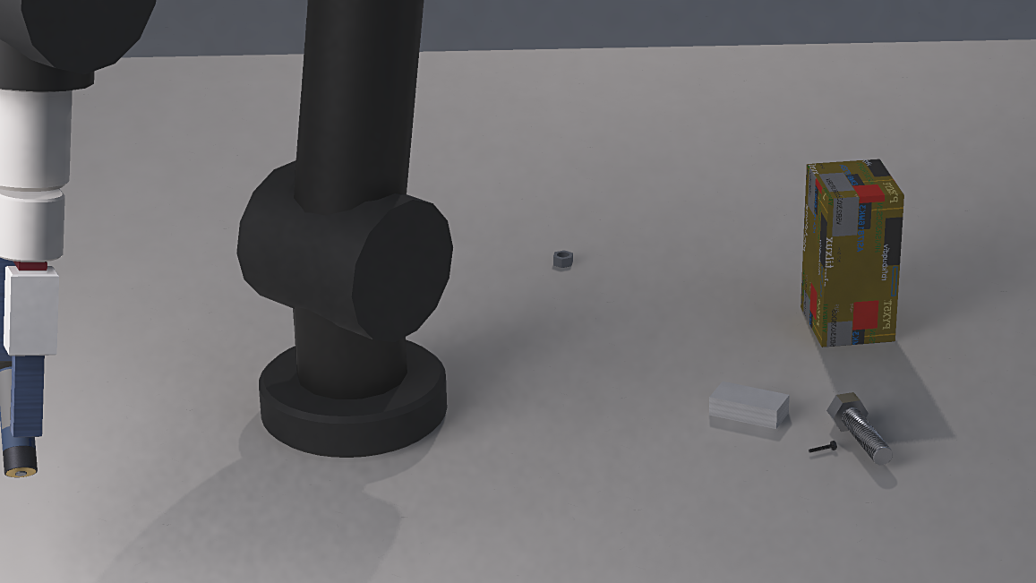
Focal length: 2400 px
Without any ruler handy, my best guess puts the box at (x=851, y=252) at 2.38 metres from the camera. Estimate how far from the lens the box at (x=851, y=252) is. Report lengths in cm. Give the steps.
Physical size ≈ 14.8 cm
Edge pixels: (848, 345), (856, 161)
Apparent size = √((856 - 848)² + (345 - 161)²) = 184 px
Depth = focal length · physical size / apparent size = 2400 · 14.8 / 184 = 193.0 cm
